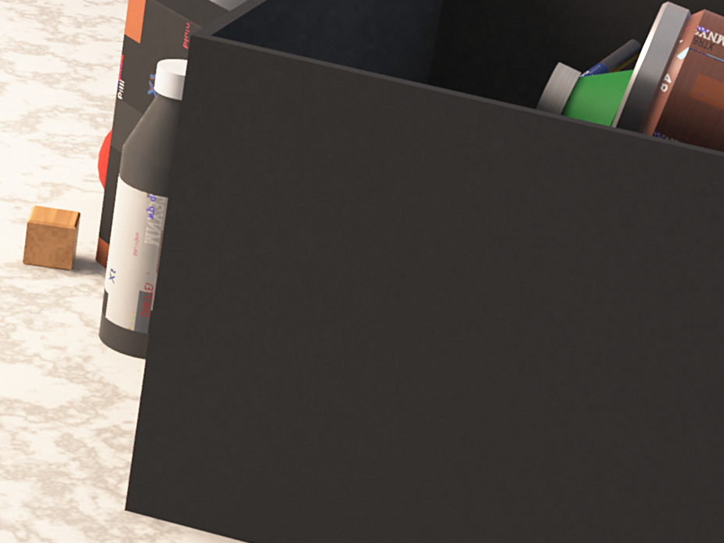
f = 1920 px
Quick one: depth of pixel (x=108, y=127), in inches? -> Approx. 54.7 inches
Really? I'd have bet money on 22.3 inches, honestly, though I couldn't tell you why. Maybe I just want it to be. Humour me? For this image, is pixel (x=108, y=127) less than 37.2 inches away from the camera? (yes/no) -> No
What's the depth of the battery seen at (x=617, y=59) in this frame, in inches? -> Approx. 43.4 inches
